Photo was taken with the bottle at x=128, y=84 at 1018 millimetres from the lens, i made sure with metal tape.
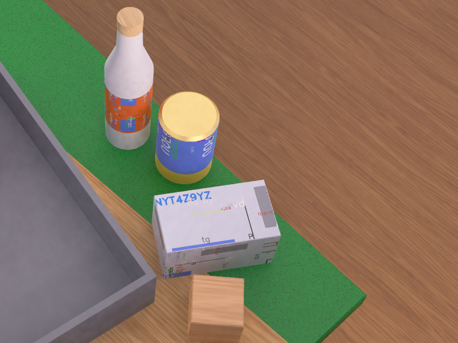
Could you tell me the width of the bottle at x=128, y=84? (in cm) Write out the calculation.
Distance from the camera ≈ 101.8 cm, as given
Edge pixels: (104, 78), (153, 78)
Size in the image = 153 - 104 = 49 px
Focal length ≈ 850 px
Real size = distance from the camera · size in the image / focal length = 101.8 · 49 / 850 = 5.9 cm
